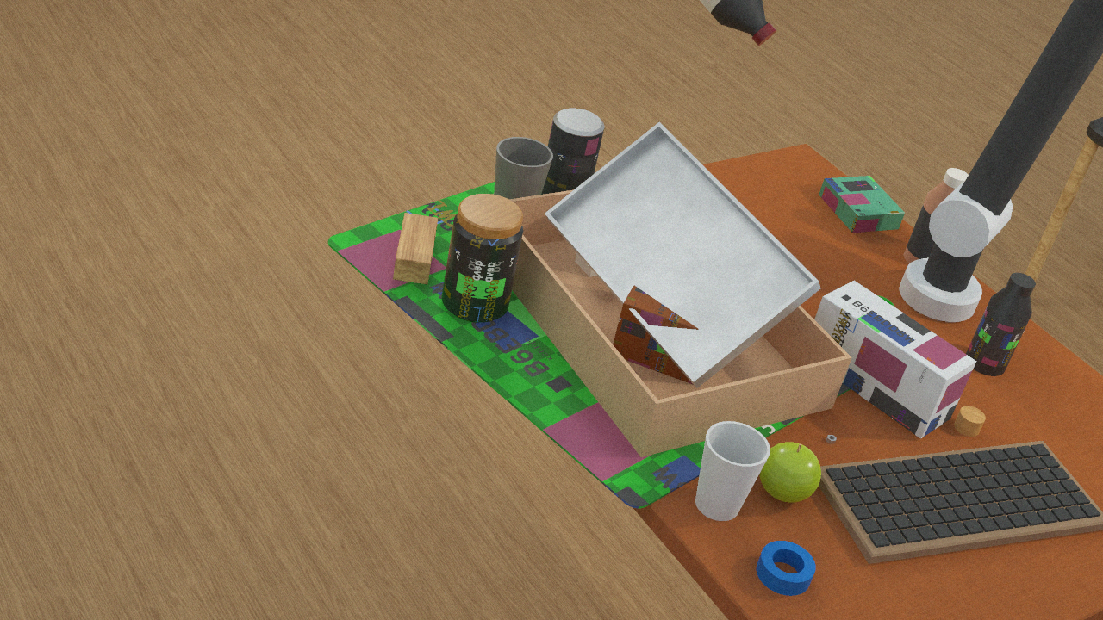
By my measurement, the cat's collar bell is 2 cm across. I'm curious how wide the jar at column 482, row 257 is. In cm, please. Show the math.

Distance ~ 157.2 cm
Edges: (448, 252), (516, 263)
Apparent size = sqrt((516 - 448)**2 + (263 - 252)**2) = 69 px
Focal length ~ 1410 px
Real size = distance * apparent size / focal length = 157.2 * 69 / 1410 = 7.7 cm
